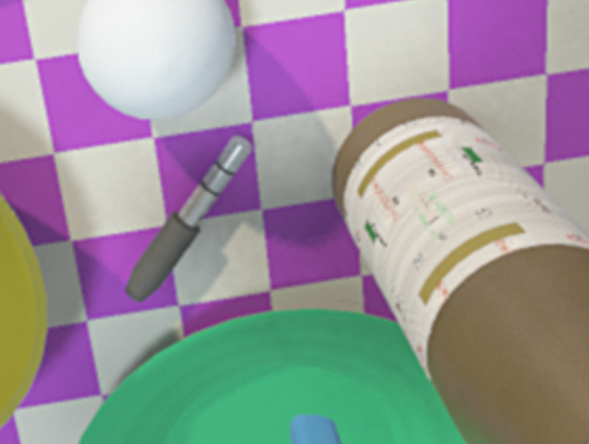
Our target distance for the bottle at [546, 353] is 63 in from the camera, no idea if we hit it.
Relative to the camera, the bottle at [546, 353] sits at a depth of 8 in.
